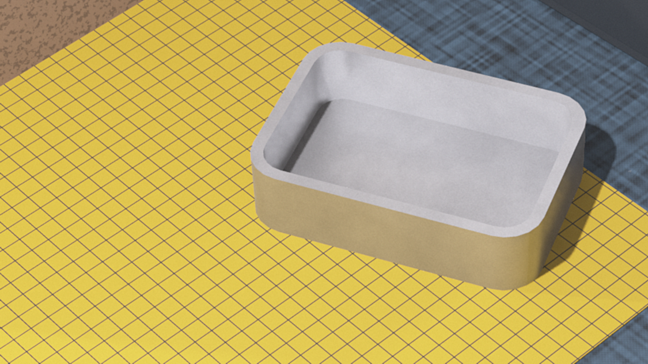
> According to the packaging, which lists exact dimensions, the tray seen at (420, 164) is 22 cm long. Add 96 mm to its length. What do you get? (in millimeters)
316 mm.
